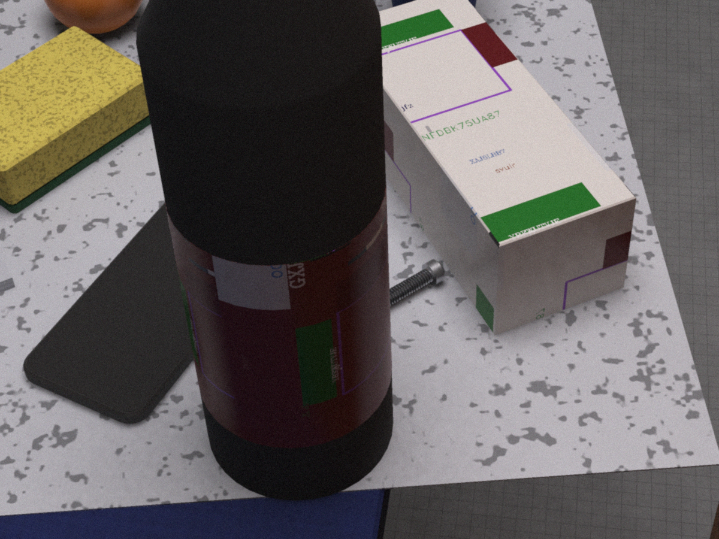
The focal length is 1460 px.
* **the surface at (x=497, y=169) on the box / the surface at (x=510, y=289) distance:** 60 mm.
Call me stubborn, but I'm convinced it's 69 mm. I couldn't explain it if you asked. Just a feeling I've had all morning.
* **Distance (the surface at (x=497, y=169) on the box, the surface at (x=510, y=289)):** 60 mm.
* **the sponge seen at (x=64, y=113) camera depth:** 802 mm.
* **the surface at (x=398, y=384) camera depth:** 706 mm.
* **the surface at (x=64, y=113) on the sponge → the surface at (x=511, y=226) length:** 269 mm.
